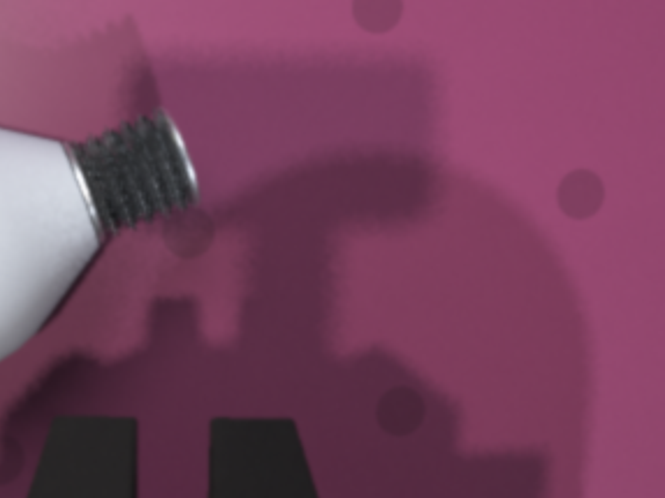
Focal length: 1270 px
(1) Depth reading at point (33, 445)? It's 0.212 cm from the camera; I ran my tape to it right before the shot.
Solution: It looks closer to 0.212 m, so I'd double-check that 0.212 cm.
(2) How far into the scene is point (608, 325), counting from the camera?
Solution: 0.239 m
